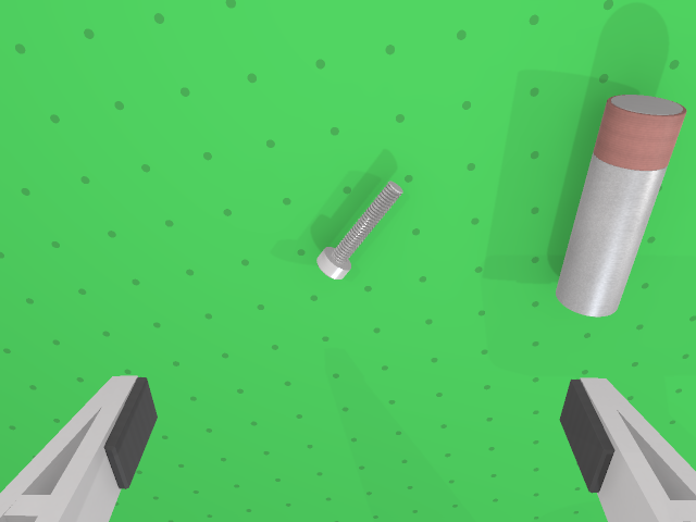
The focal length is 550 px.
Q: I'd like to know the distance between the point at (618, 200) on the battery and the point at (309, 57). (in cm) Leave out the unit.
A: 10.1
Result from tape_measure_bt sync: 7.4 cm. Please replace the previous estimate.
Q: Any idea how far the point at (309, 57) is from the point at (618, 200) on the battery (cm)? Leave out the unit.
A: 7.4
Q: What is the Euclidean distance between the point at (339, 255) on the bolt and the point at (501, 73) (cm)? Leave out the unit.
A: 5.5
